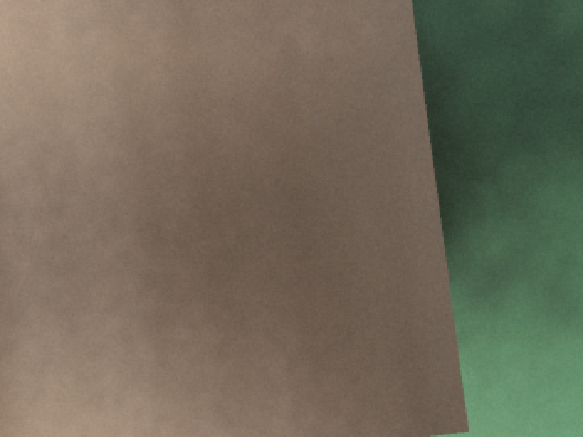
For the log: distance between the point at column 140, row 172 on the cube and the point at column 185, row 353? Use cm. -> 1.2 cm.
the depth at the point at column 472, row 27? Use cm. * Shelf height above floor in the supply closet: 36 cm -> 8.4 cm.
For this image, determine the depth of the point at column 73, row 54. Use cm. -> 5 cm.
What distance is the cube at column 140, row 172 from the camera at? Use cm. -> 5 cm.
